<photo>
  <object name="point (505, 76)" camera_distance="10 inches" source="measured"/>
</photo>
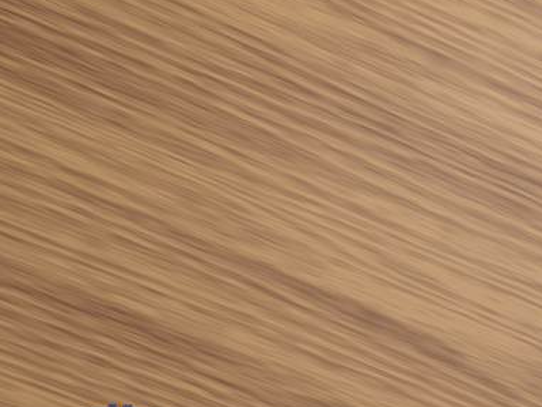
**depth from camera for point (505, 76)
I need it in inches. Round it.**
10 inches

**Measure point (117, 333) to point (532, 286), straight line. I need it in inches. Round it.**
5 inches

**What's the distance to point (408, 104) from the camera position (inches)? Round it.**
10 inches

